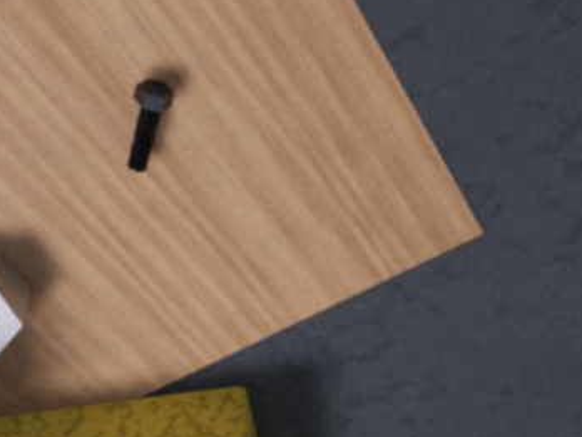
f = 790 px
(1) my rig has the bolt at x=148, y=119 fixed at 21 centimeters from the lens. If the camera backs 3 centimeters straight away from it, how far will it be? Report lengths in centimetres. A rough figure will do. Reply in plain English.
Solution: That would be 24 centimeters.
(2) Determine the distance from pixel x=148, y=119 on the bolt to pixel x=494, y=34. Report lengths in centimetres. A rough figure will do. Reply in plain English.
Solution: I get 9 centimeters.
